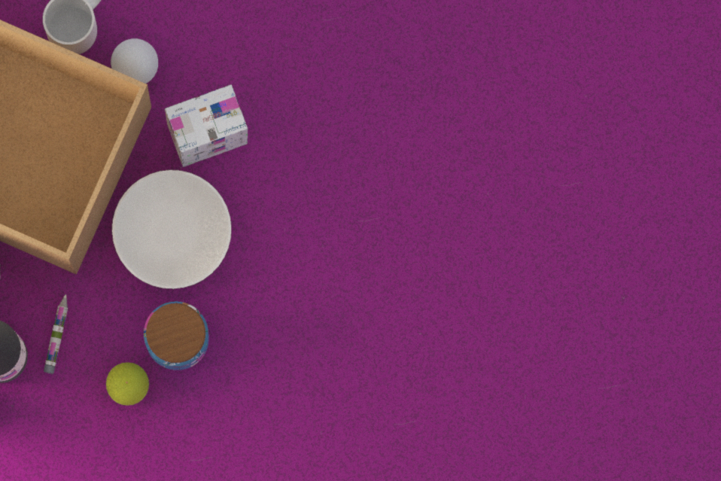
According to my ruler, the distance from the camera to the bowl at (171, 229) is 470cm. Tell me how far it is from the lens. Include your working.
Depth ≈ 470.0 cm (your figure)
No estimate is needed, so the answer is 470.0 cm.
